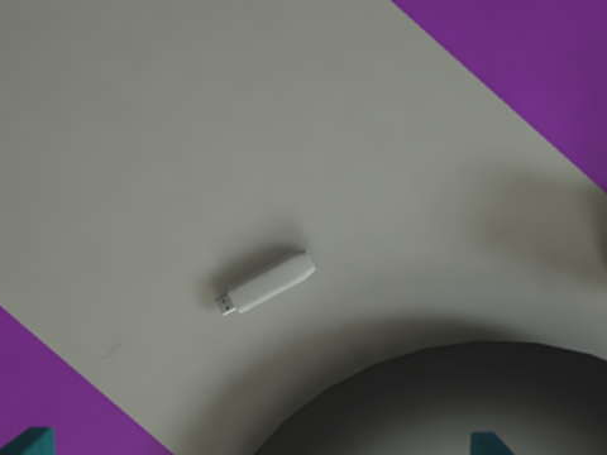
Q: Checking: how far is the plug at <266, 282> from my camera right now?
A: Along the camera's viewing axis, the plug at <266, 282> is 24cm out.
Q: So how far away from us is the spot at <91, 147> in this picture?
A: The spot at <91, 147> has a depth from the camera of 24cm.
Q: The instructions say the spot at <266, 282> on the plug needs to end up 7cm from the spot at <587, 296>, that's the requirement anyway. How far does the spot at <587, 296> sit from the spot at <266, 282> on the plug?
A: Straight-line distance, the spot at <266, 282> on the plug to the spot at <587, 296>: 14cm.
